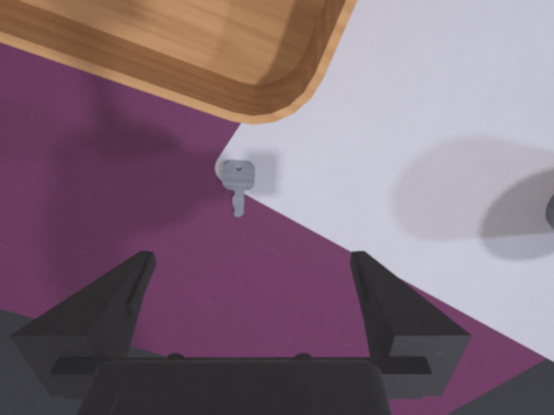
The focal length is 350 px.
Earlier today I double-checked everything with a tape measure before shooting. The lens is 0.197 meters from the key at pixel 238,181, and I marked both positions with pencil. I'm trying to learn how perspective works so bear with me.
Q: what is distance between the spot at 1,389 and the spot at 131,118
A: Around 1.73 meters.
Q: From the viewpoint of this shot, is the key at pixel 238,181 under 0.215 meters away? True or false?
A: True.
